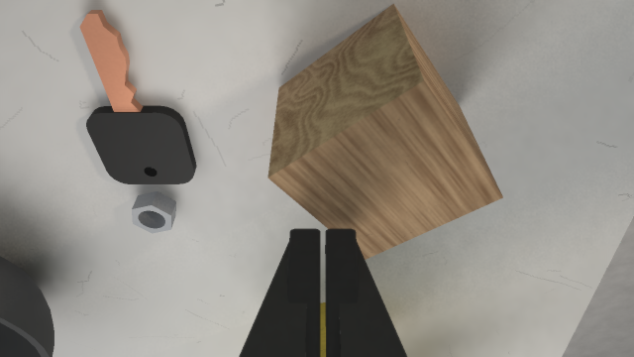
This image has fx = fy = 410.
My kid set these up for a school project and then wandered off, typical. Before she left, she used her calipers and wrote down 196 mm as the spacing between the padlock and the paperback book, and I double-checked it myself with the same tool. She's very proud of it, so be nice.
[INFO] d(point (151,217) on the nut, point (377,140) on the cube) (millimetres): 98
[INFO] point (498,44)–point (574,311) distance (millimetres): 154
